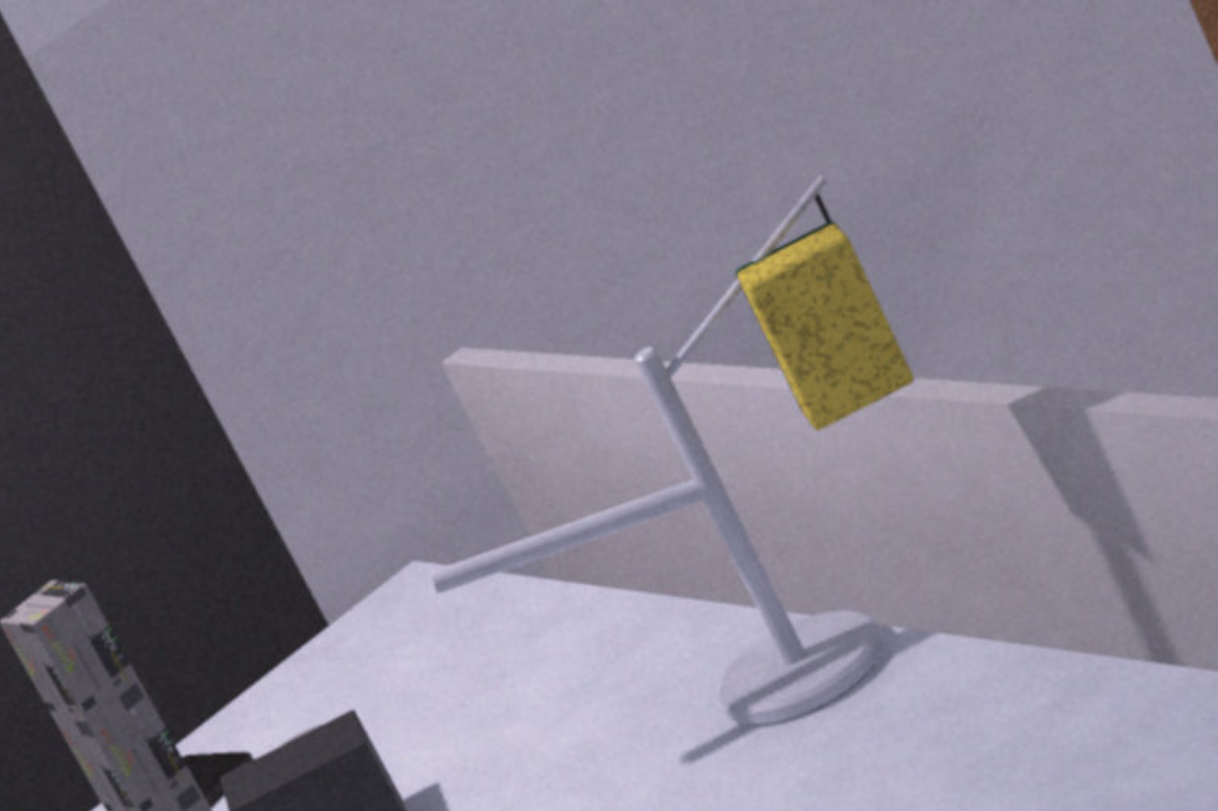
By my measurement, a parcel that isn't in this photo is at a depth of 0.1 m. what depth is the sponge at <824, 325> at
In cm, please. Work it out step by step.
True size ~ 6.6 cm
Endpoints: (772, 350), (876, 300)
Size in pixels = sqrt((876 - 772)**2 + (350 - 300)**2) = 115 px
Focal length ~ 4690 px
Depth = focal length * true size / size in pixels = 4690 * 6.6 / 115 = 269.2 cm
